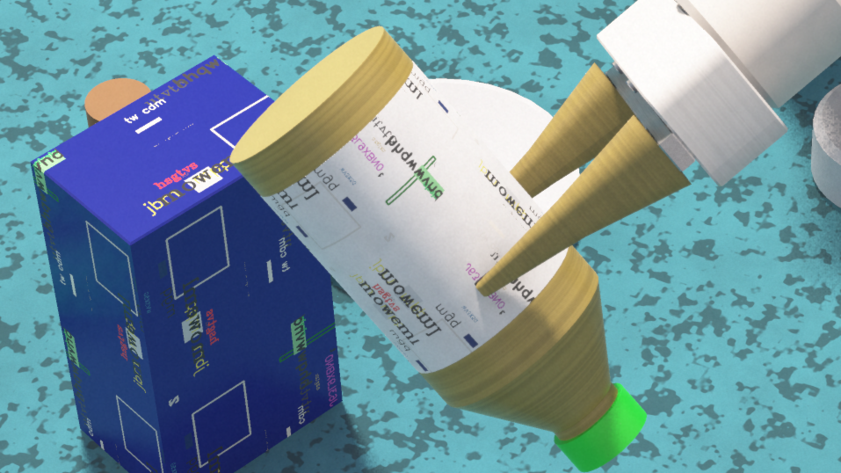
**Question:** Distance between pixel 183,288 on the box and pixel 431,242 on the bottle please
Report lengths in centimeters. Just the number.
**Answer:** 31.2

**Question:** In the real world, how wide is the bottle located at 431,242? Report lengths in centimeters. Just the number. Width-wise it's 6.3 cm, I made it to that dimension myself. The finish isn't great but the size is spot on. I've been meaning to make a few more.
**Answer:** 6.3

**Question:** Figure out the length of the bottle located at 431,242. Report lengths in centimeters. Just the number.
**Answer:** 15.8

